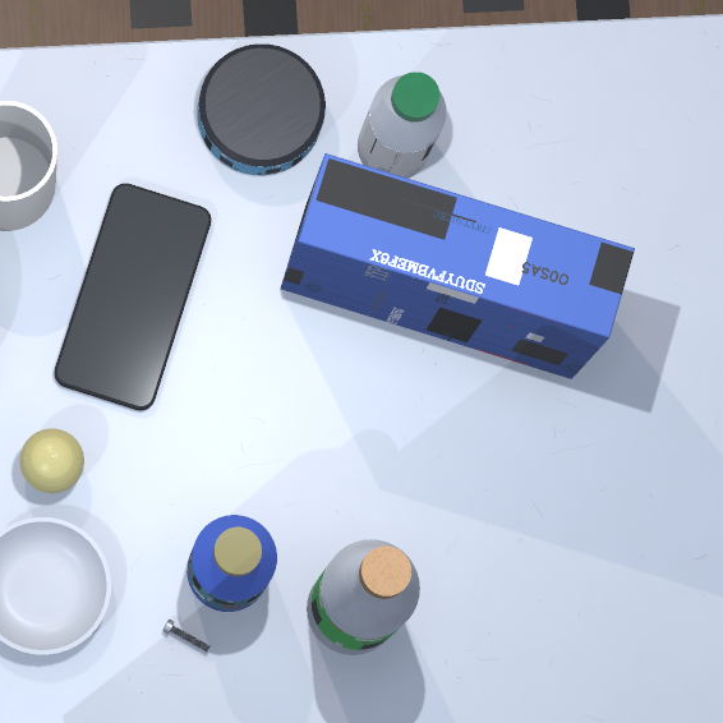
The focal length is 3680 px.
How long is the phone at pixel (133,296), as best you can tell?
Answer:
0.14 m.
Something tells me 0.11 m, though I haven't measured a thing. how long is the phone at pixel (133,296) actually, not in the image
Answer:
0.14 m.
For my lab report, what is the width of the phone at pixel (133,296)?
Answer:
0.07 m.
